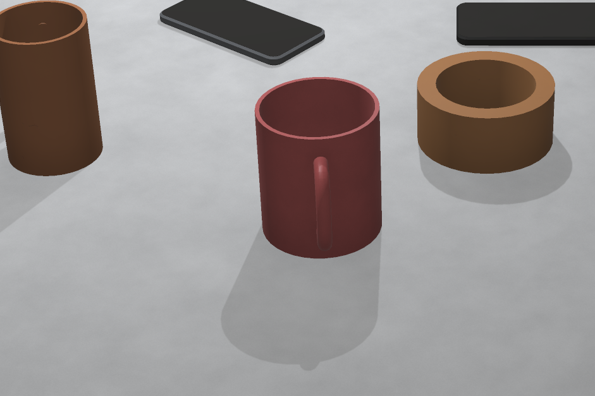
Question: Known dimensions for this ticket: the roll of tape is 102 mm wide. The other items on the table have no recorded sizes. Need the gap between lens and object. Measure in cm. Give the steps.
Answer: Physical size = 10.2 cm, as given
Opposite edges: (417, 112), (553, 112)
Apparent size = 553 - 417 = 136 px
Focal length ≈ 1600 px
Depth = focal length · physical size / apparent size = 1600 · 10.2 / 136 = 120.0 cm
